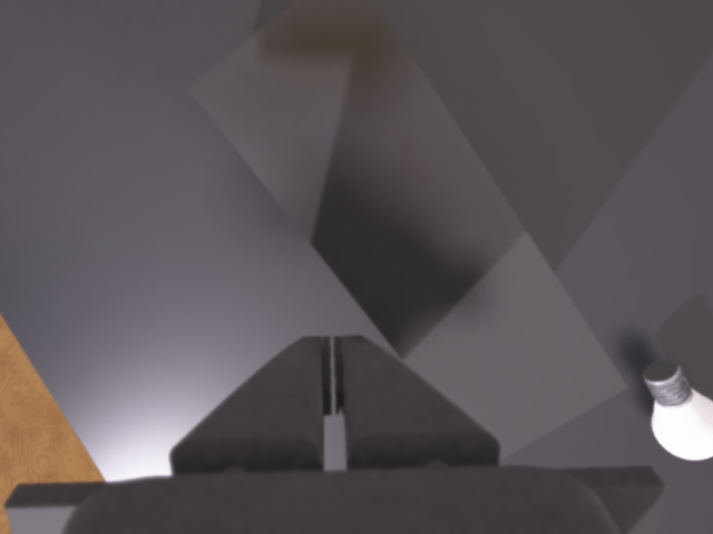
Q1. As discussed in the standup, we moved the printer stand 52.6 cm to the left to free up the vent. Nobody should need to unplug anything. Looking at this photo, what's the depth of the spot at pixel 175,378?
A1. Roughly 24.4 cm.

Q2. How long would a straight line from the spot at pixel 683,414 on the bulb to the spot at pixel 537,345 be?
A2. Roughly 11.1 cm.

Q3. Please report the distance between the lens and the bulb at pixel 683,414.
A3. Roughly 23.2 cm.

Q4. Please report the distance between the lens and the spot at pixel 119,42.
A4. Roughly 19.8 cm.

